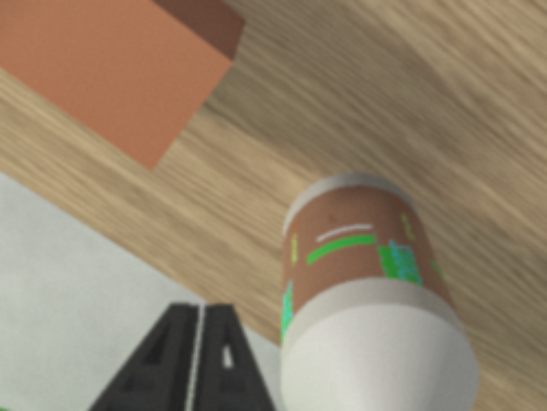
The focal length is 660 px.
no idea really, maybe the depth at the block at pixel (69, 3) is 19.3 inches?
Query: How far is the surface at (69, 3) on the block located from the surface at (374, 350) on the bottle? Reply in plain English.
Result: Roughly 5.8 inches in a straight line.
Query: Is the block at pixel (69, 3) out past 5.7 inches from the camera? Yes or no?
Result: Yes.
